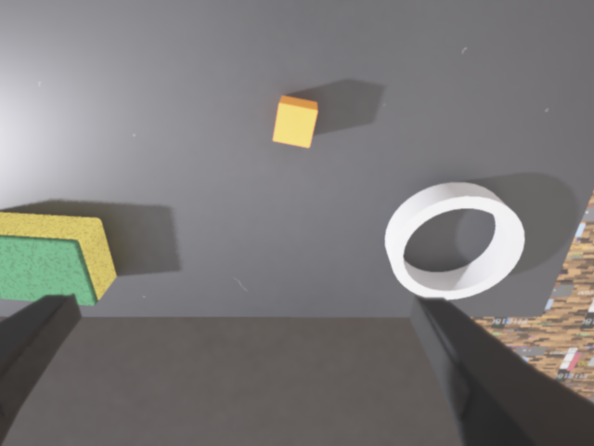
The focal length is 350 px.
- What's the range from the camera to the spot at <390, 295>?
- 0.324m.
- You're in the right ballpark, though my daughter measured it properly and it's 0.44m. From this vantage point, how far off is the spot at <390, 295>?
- 0.44m.
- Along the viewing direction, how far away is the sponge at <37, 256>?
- 0.36m.
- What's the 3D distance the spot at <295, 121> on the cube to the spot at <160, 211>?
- 0.193m.
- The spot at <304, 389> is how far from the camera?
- 0.842m.
